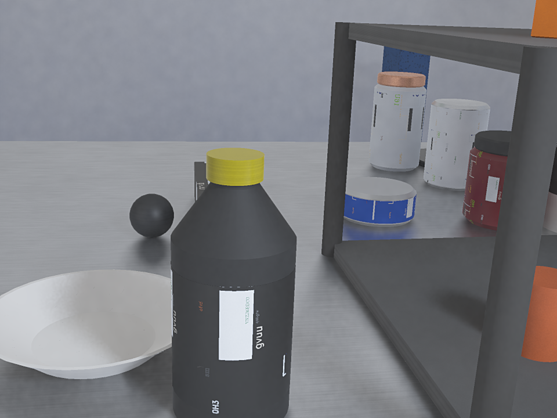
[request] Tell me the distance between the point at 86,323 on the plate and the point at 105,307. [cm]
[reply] 2.3 centimetres
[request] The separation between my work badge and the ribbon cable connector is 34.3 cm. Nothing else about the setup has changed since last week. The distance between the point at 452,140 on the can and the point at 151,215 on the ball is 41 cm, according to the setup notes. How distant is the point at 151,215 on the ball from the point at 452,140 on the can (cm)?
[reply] 41 centimetres
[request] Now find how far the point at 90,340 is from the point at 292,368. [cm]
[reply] 13.6 centimetres
